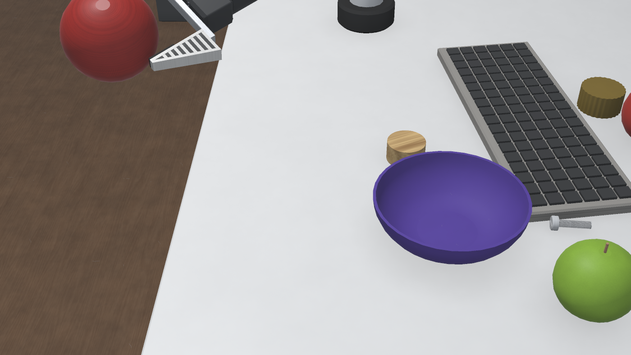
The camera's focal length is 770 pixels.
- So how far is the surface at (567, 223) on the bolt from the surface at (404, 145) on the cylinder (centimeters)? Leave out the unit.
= 19.7
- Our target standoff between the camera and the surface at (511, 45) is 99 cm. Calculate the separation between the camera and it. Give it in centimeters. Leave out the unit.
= 106
